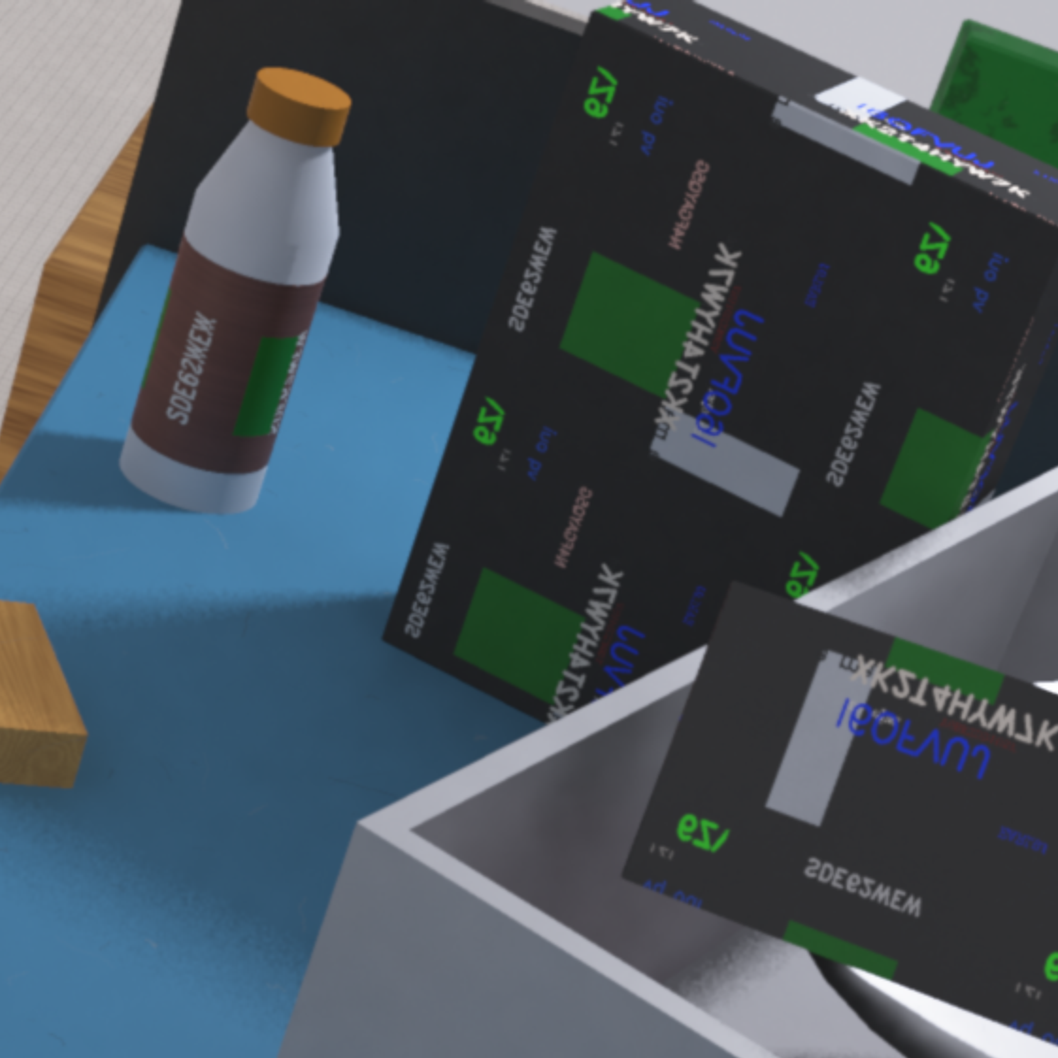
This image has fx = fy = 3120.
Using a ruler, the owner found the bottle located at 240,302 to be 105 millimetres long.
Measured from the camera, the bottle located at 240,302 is 708 millimetres away.
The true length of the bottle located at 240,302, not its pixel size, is 105 millimetres.
